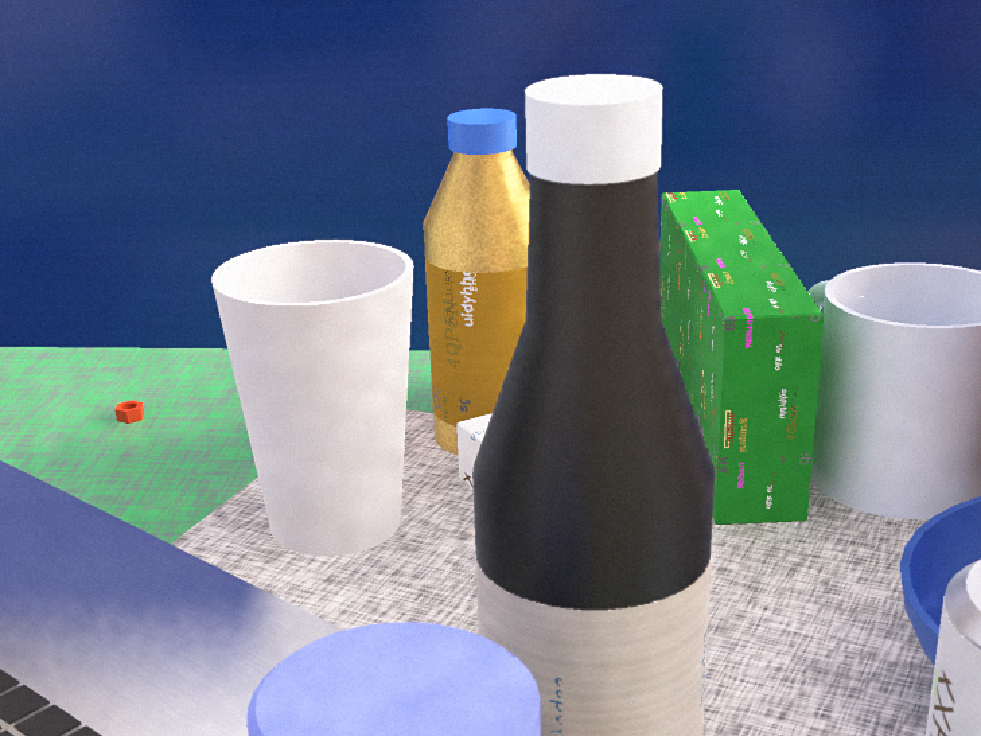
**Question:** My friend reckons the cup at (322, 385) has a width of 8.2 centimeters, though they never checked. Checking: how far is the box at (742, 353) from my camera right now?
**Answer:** 58.7 centimeters.

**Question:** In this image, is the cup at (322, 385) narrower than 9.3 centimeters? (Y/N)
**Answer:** Y.

